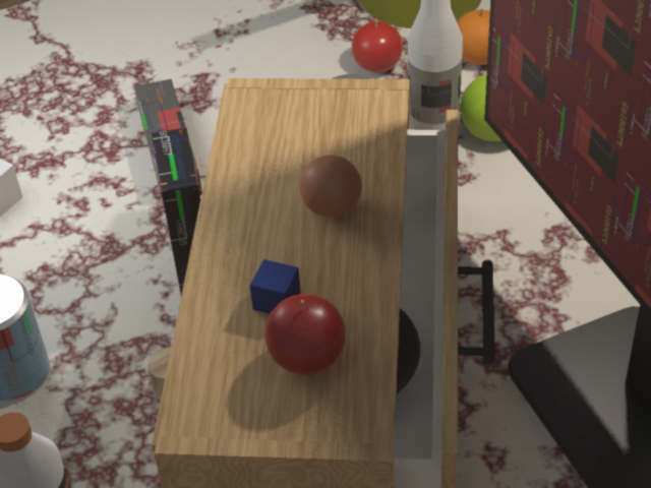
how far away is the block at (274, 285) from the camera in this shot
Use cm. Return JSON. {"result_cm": 108}
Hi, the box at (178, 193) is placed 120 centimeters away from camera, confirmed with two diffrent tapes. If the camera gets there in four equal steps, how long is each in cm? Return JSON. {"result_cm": 30}
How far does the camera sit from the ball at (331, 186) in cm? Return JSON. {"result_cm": 110.9}
